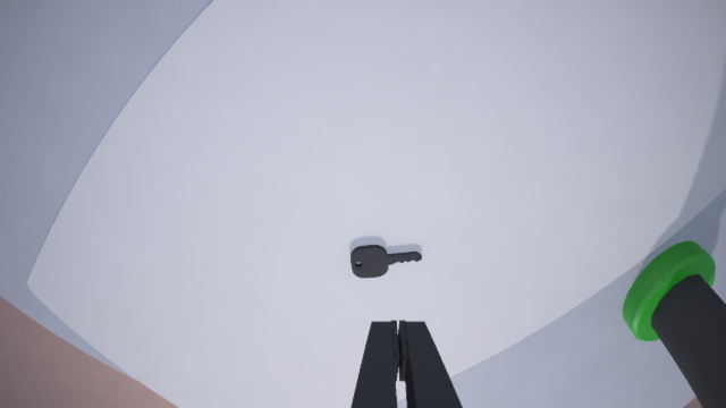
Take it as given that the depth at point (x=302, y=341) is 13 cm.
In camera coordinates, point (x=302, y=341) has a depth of 13 cm.
